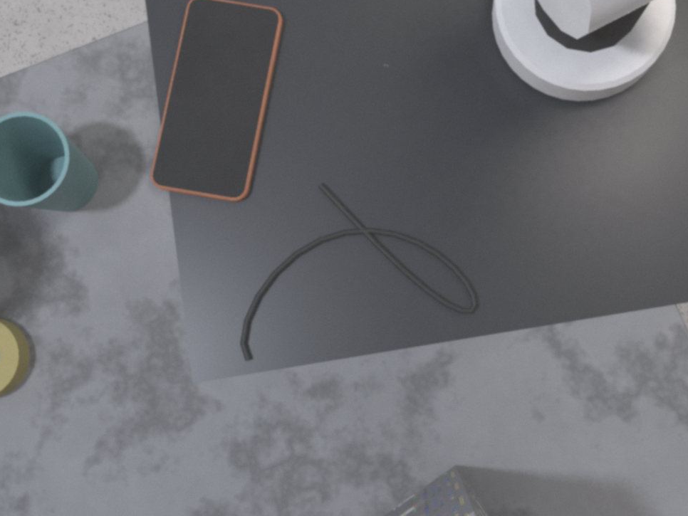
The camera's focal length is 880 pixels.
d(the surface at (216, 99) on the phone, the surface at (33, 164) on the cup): 146mm.
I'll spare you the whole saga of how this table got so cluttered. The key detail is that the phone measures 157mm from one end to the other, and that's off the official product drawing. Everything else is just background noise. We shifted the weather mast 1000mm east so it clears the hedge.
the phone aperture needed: 77mm.
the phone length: 157mm.
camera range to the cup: 669mm.
